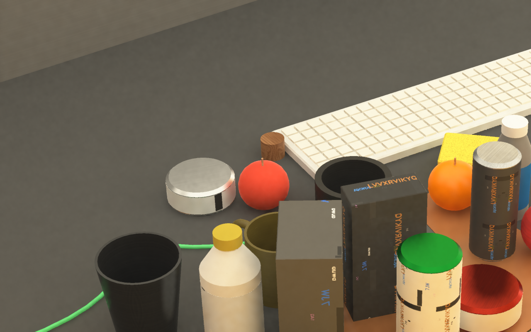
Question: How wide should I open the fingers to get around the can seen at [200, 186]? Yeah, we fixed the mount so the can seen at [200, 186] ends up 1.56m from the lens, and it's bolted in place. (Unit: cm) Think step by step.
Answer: Distance ≈ 156.0 cm (from the question)
Endpoints: (166, 189), (234, 184)
Size in the image = sqrt((234 - 166)^2 + (189 - 184)^2) = 68 px
Focal length ≈ 1360 px
Real size = distance * size in the image / focal length = 156.0 * 68 / 1360 = 7.8 cm
